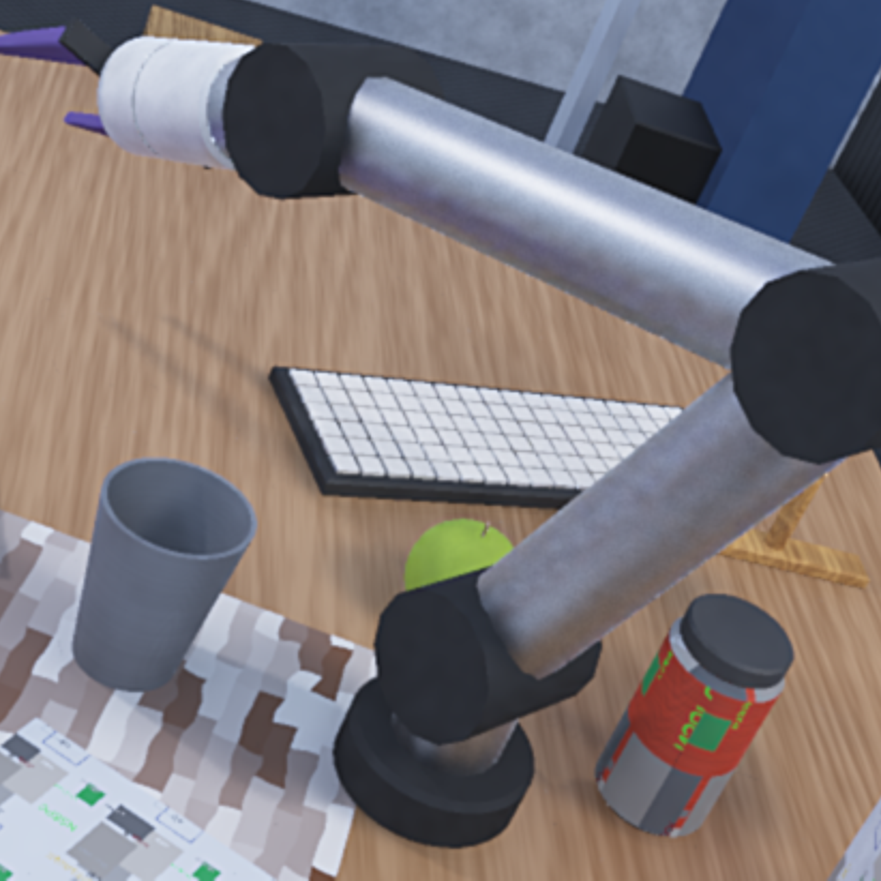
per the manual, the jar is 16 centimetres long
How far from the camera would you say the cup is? 104.6 centimetres
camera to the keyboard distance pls 145.3 centimetres
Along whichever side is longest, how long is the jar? 16 centimetres
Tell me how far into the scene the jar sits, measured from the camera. 113.4 centimetres
